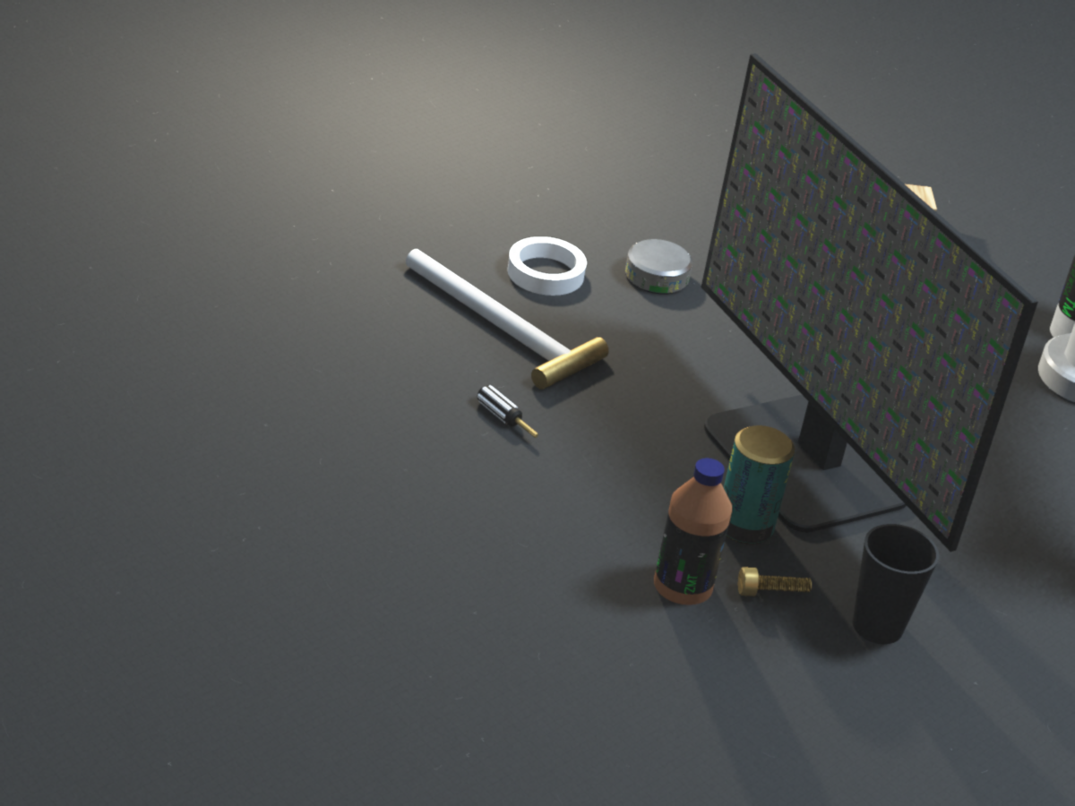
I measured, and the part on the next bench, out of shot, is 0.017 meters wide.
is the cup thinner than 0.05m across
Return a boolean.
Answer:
False
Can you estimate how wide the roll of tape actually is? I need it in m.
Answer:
0.1
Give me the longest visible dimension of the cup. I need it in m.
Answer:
0.13
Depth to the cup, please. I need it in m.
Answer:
2.13
